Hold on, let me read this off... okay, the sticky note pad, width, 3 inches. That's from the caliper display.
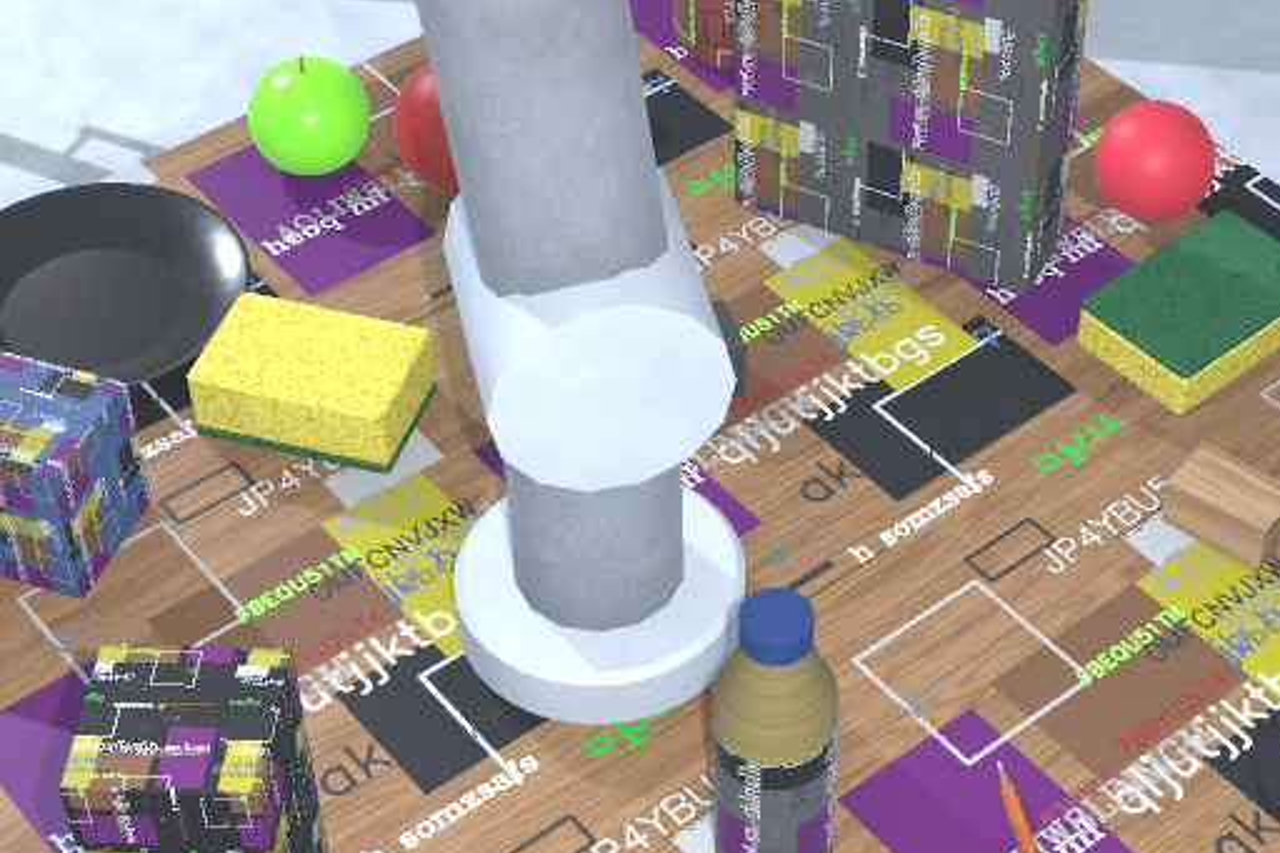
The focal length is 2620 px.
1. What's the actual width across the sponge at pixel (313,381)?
In reality, the sponge at pixel (313,381) is 3 inches wide.
